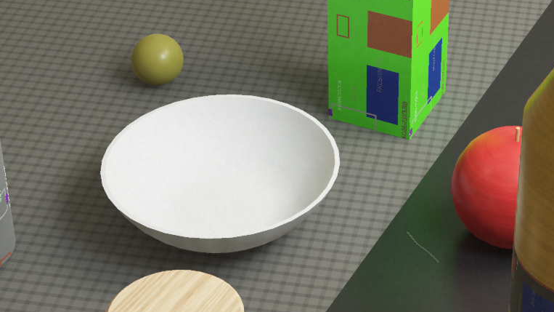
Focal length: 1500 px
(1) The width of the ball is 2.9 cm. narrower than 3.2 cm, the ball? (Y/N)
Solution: Y
